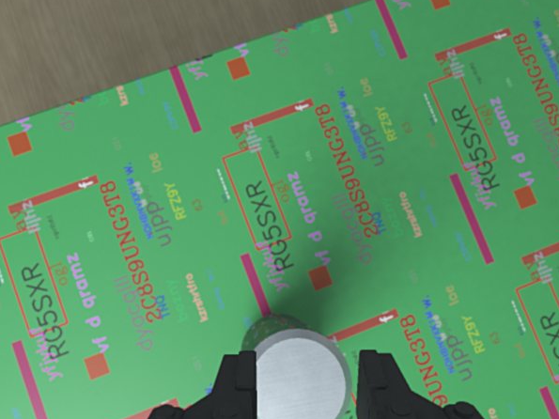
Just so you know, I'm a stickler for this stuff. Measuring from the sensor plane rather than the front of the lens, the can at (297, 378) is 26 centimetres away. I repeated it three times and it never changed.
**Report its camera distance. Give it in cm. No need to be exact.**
The z-distance from the camera to the can at (297, 378) is 26 centimetres.

